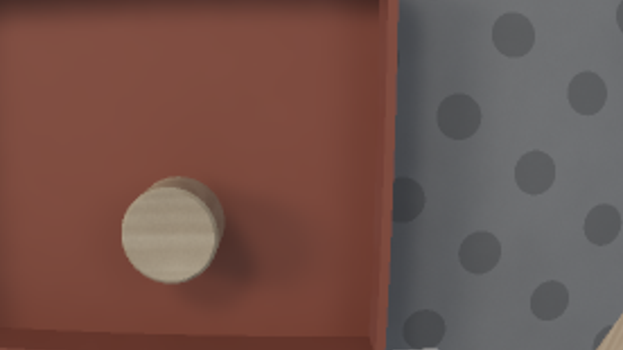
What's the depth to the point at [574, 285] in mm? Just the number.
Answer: 205
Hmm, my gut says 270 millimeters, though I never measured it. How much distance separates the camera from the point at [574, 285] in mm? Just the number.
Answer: 205
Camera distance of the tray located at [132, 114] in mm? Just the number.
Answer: 190
